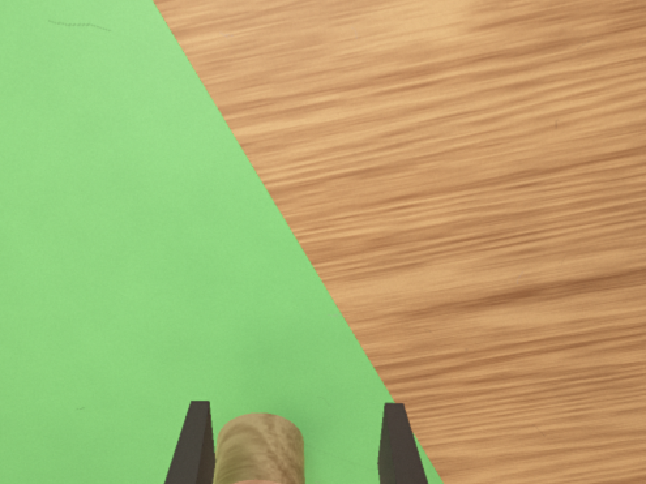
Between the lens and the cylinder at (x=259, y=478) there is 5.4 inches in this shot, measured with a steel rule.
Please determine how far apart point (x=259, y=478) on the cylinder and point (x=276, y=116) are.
3.1 inches
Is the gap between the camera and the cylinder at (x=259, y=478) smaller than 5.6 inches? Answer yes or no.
yes
